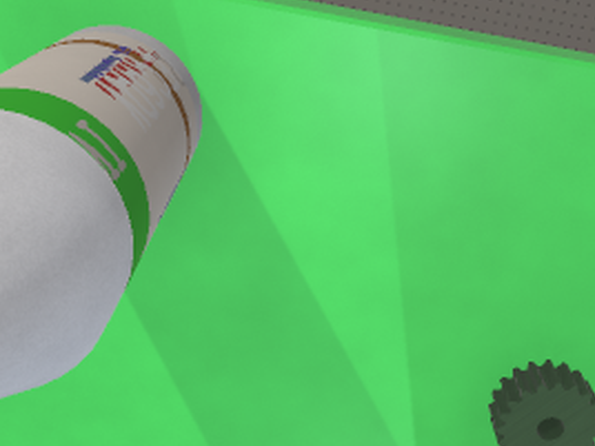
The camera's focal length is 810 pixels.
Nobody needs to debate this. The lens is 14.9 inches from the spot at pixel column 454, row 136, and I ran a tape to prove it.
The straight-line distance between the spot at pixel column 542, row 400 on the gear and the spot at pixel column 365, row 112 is 6.8 inches.
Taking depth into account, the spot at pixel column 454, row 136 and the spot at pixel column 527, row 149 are 1.4 inches apart.
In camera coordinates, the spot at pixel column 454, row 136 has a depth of 14.9 inches.
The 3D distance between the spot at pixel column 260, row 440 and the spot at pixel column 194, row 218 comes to 5.4 inches.
